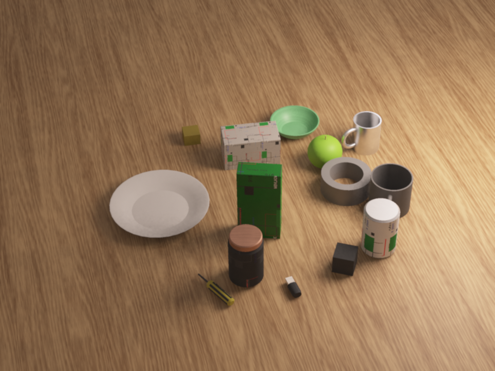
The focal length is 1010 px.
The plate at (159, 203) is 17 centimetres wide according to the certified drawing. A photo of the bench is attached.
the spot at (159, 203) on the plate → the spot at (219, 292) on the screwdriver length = 24 centimetres
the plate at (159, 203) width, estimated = 17 centimetres
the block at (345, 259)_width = 4 centimetres
